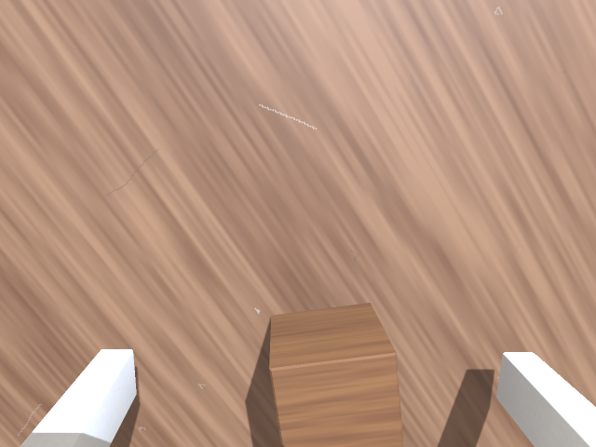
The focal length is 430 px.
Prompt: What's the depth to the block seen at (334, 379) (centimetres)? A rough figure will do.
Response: 9 cm.

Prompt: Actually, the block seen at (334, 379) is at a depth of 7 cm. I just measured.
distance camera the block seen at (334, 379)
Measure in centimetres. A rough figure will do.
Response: 7 cm.

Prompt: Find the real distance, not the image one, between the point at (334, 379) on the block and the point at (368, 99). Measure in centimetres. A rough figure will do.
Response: 5 cm.

